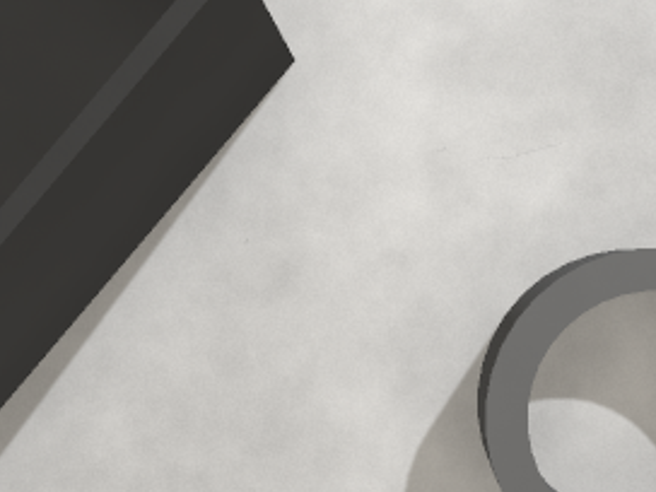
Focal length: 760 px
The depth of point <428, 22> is 248 mm.
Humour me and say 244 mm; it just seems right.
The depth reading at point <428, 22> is 248 mm.
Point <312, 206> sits 251 mm from the camera.
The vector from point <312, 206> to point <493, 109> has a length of 67 mm.
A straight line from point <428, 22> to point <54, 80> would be 123 mm long.
